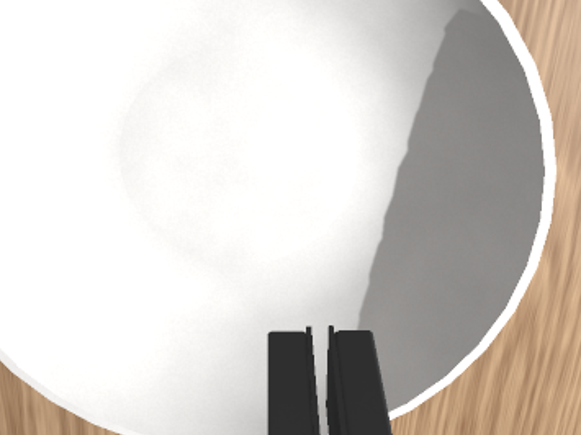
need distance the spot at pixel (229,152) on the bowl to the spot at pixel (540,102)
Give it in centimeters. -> I'd say 9.4 centimetres.
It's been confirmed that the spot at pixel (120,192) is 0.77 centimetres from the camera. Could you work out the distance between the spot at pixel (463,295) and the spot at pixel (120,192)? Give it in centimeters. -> Roughly 11.2 centimetres in a straight line.
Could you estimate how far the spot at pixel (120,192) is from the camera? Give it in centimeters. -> I think there's been a mix-up: it looks like 26.3 centimetres, not 0.77 centimetres.
